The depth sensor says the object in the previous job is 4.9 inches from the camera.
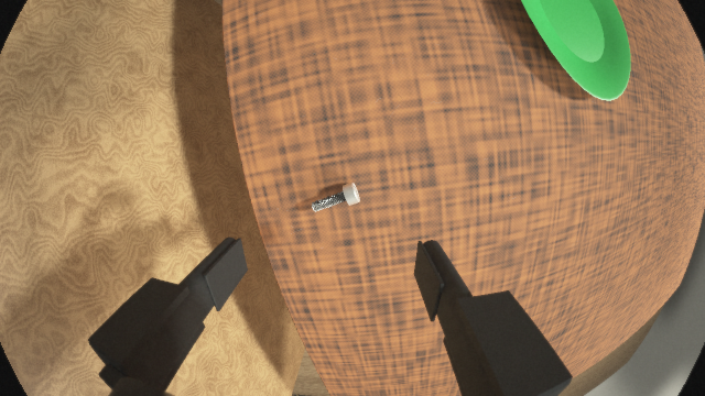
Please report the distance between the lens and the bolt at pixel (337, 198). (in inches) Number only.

6.6

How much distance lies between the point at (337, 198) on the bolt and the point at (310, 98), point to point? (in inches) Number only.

3

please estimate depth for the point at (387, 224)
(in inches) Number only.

7.2

